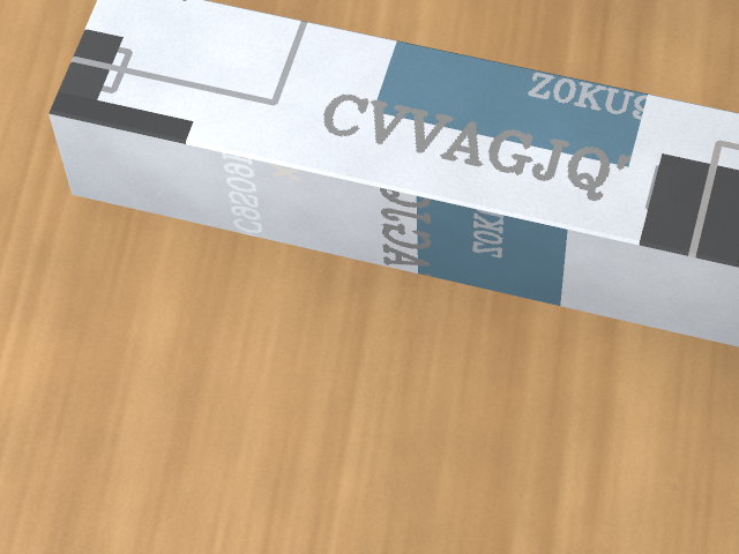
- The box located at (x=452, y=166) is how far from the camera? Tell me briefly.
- Maybe 55 cm.
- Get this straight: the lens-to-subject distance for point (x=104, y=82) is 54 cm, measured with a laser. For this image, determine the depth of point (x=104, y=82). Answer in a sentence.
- No need to estimate: it's 54 cm.
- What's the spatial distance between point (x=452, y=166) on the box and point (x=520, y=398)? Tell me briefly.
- Straight line: 6.2 cm.
